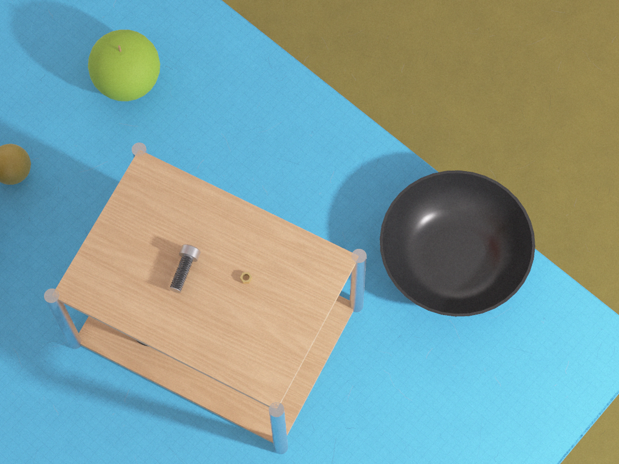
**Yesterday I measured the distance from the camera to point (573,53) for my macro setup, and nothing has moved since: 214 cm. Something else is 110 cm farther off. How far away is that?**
It works out to 324 cm.

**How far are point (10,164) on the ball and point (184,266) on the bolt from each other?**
I get 23 cm.

